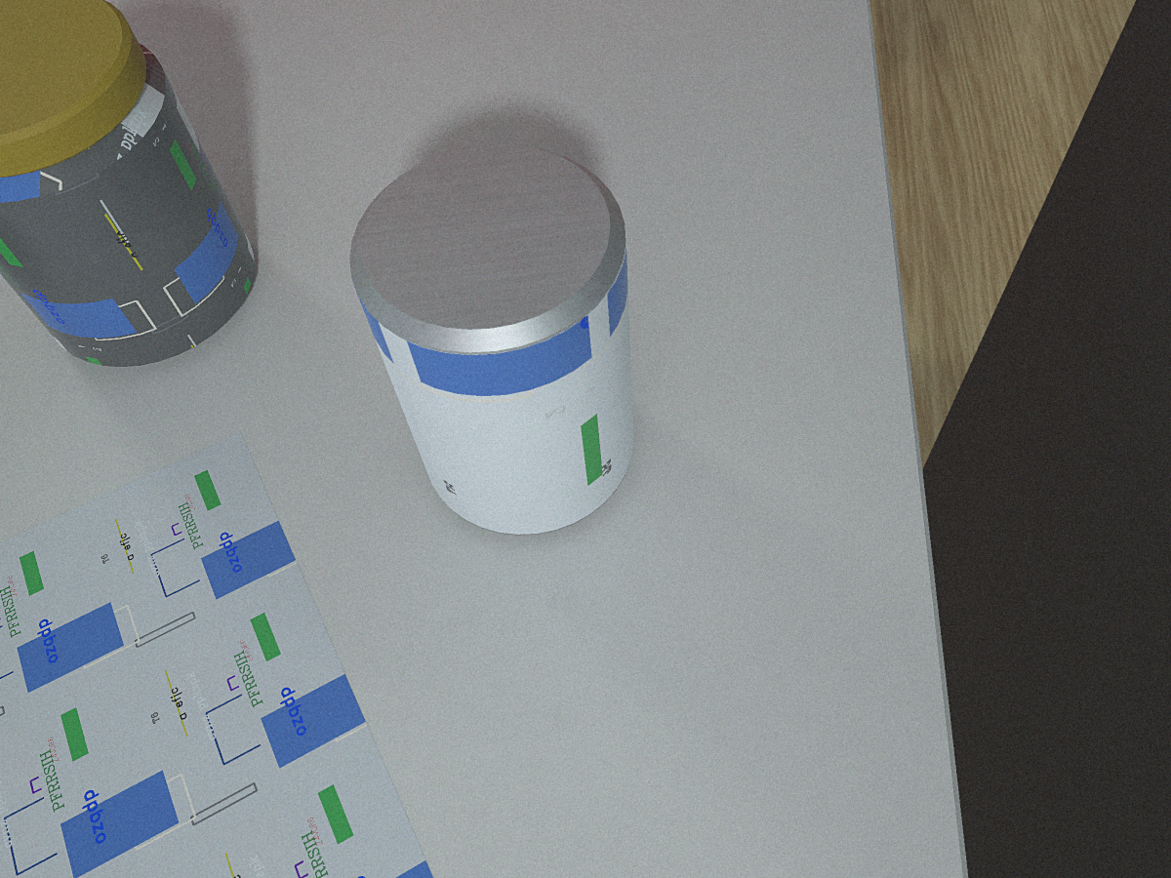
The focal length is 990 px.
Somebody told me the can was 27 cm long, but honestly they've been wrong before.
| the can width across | 7.1 cm |
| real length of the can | 12.4 cm |
